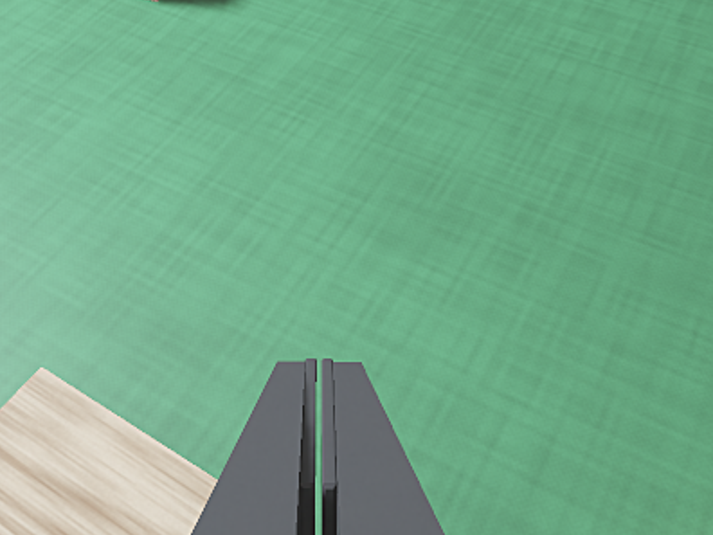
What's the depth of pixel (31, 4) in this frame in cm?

Estimated at 28.5 centimetres.

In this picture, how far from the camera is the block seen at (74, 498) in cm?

Looks like 14.7 centimetres.

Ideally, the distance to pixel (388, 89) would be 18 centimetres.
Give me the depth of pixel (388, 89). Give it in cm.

Around 25.6 centimetres.

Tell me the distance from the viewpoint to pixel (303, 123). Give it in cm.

Looks like 24.6 centimetres.

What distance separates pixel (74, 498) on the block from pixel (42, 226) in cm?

They're about 9.9 centimetres apart.

